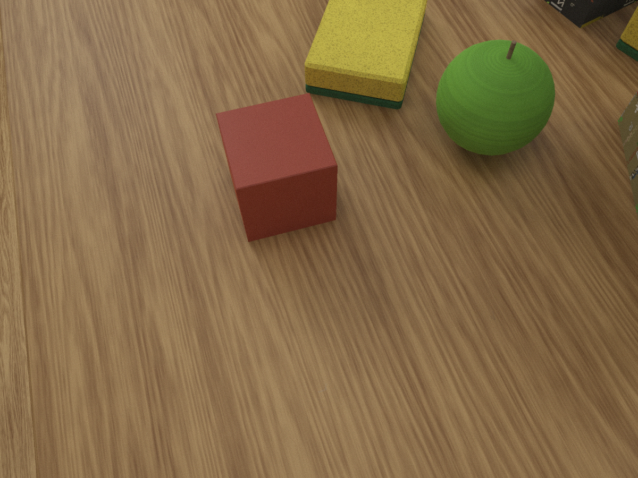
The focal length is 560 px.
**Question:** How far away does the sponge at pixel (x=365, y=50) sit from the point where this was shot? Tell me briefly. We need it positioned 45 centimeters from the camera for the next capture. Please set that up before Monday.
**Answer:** 34.4 centimeters from the camera.

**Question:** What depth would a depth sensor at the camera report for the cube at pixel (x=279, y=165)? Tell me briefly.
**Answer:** 26.8 centimeters, roughly.

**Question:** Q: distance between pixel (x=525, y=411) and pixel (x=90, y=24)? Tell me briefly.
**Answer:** My estimate is 37.3 centimeters.

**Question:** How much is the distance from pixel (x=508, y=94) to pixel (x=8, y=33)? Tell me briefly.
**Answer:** Approximately 34 centimeters.

